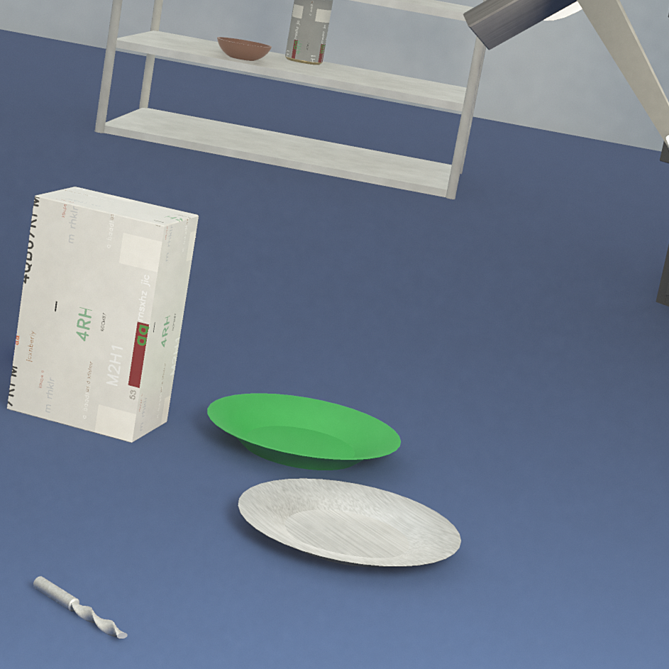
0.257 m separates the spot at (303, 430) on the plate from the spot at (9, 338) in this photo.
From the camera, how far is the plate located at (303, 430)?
1.134 m
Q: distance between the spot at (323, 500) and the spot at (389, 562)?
0.102 m
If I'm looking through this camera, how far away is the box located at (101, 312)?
1.047 m
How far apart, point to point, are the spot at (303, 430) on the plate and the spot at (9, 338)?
0.257 m
